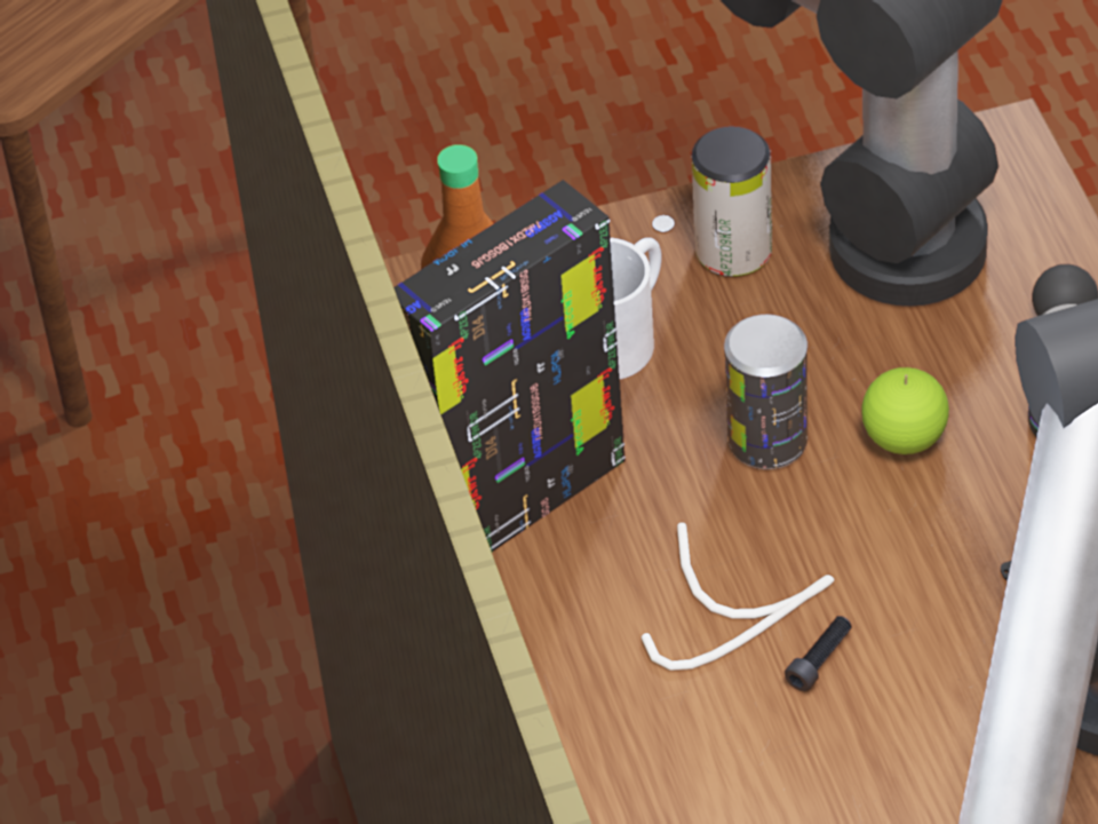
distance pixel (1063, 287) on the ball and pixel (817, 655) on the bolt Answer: I'd say 0.41 m.
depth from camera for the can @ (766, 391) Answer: That's 3.02 m.
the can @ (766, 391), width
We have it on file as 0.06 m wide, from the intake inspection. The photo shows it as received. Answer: 0.06 m
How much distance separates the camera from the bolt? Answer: The camera is 2.75 m from the bolt.
